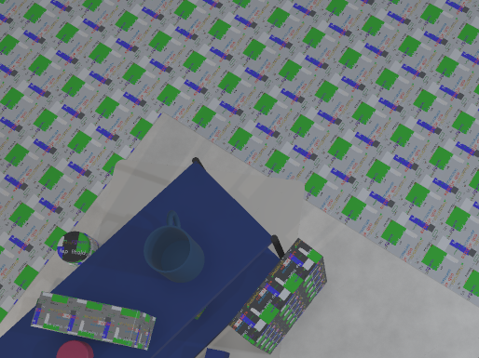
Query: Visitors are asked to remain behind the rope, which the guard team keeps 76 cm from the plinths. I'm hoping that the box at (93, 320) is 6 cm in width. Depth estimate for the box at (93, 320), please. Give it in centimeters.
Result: 106
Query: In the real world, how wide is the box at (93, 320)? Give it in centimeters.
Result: 5
